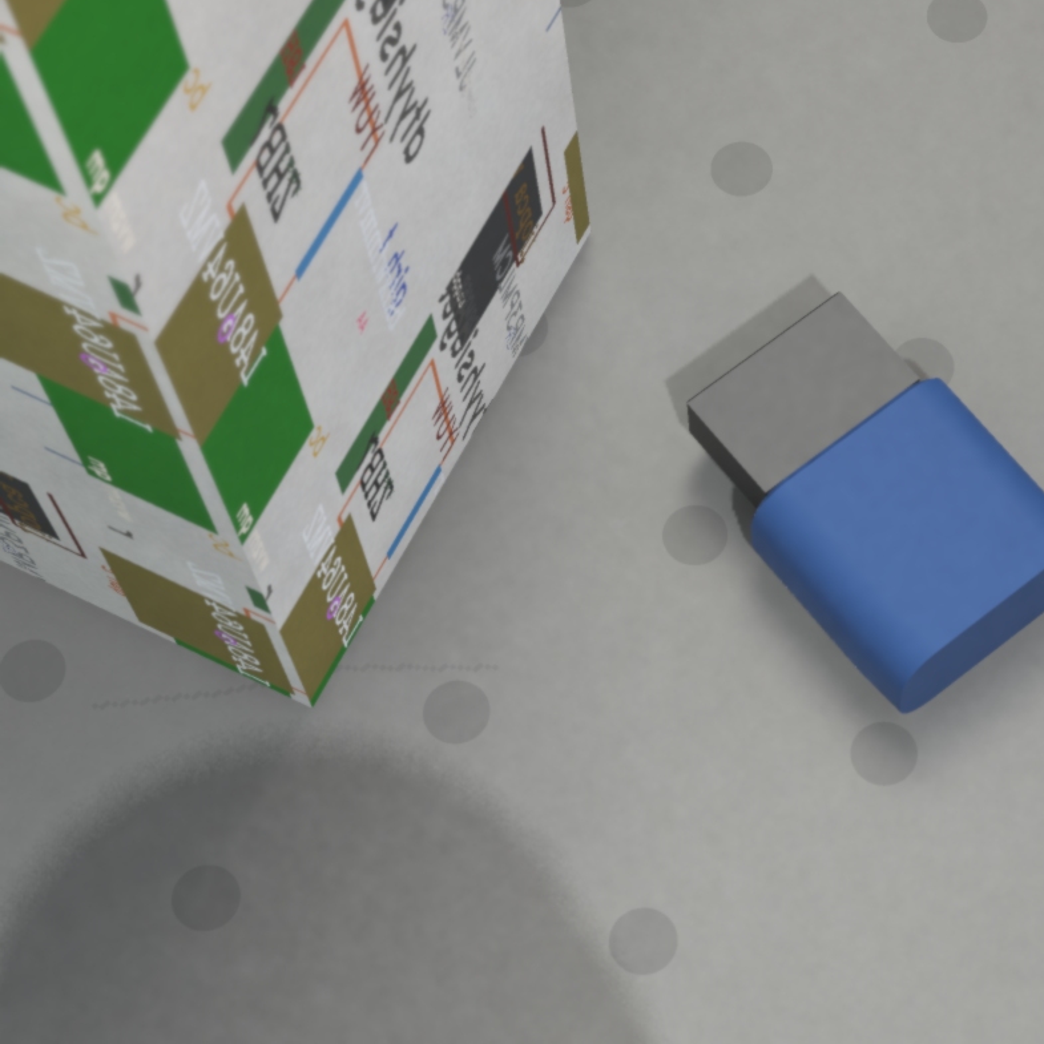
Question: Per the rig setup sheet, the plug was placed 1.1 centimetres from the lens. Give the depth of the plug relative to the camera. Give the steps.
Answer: 1.1 centimetres can't be right, so I'll go by the picture.
Actual size ≈ 2.7 cm
Edge pixels: (780, 580), (972, 414)
Apparent size = √((972 - 780)² + (580 - 414)²) = 254 px
Focal length ≈ 3160 px
Distance = focal length · actual size / apparent size = 3160 · 2.7 / 254 = 33.6 cm
